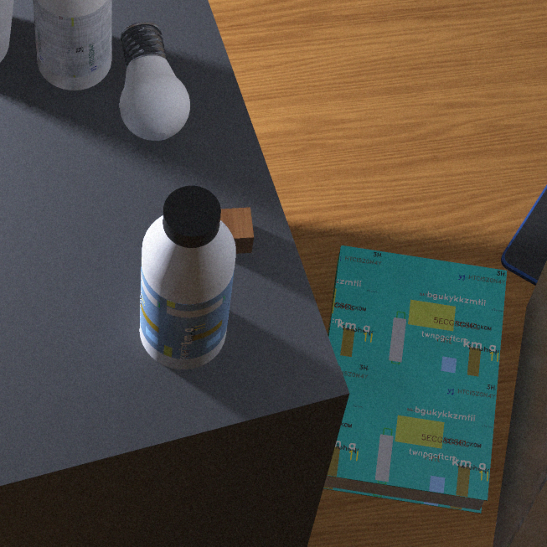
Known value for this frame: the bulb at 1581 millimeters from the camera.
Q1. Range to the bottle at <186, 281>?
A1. 1398 millimeters

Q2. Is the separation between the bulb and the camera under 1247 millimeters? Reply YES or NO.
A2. NO

